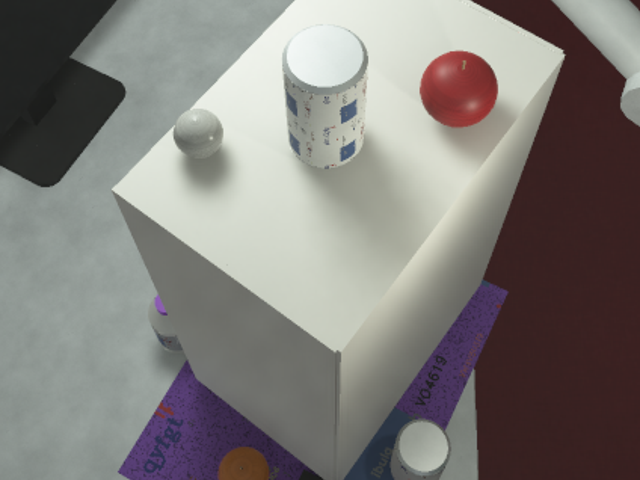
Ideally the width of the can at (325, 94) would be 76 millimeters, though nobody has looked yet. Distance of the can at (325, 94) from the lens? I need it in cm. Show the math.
Physical size ≈ 6.2 cm
Opposite edges: (286, 96), (366, 96)
Apparent size = 366 − 286 = 80 px
Focal length ≈ 910 px
Depth = focal length × physical size ÷ apparent size = 910 × 6.2 ÷ 80 = 70.5 cm
